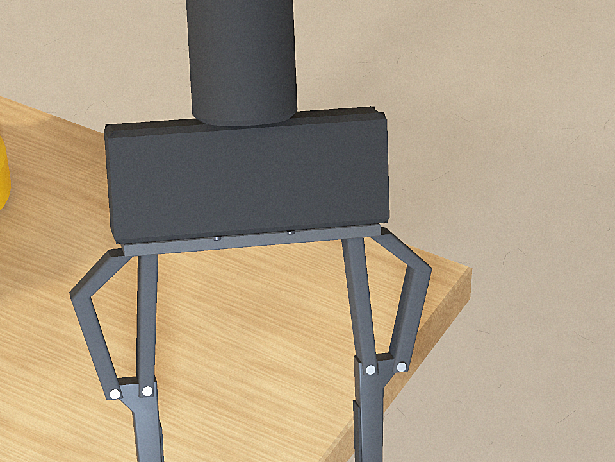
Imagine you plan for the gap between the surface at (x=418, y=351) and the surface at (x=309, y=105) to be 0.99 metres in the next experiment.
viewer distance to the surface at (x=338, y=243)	1.1 metres
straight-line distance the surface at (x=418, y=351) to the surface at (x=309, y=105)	1.59 metres
